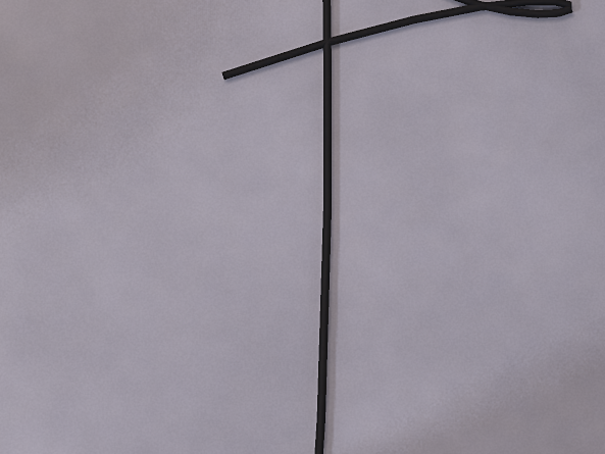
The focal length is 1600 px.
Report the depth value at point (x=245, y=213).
583 mm
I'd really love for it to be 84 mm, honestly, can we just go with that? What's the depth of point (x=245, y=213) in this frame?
583 mm
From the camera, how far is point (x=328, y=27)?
599 mm
